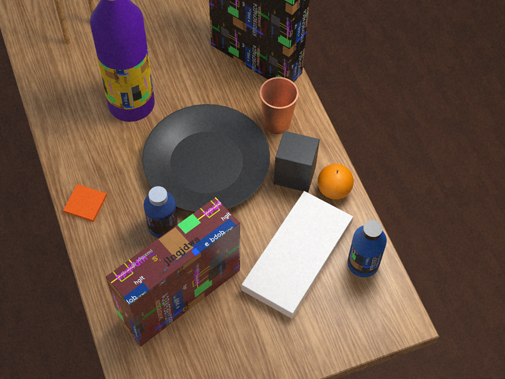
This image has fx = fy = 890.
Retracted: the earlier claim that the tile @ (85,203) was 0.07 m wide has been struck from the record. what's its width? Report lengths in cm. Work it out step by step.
Distance ≈ 156.0 cm
Edge pixels: (70, 197), (100, 207)
Span in the image = √((100 - 70)² + (207 - 197)²) = 32 px
Physical span = distance × span in the image / focal length = 156.0 × 32 / 890 = 5.6 cm
